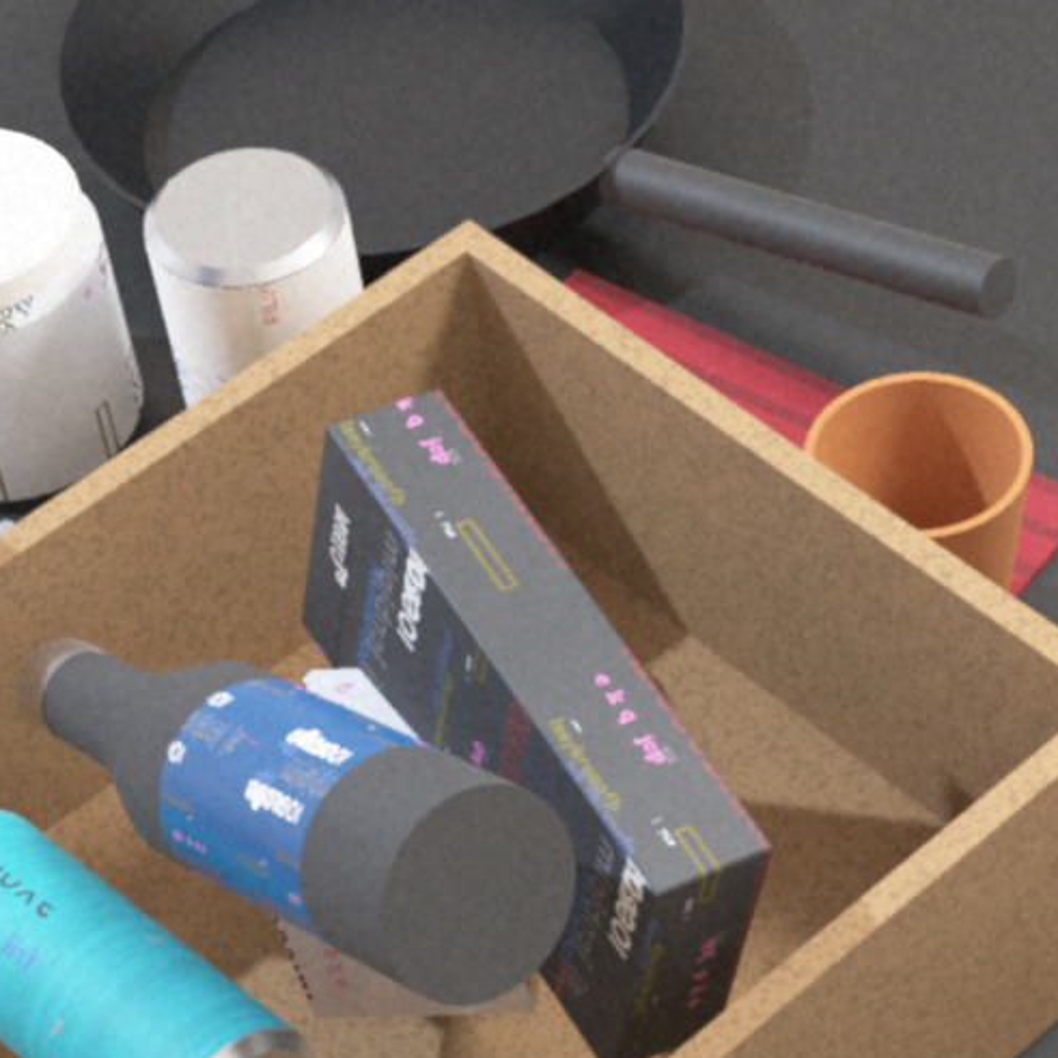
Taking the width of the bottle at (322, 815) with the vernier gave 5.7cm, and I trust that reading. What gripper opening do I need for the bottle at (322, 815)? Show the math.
Physical size = 5.7 cm (given)
Answer: 5.7 cm
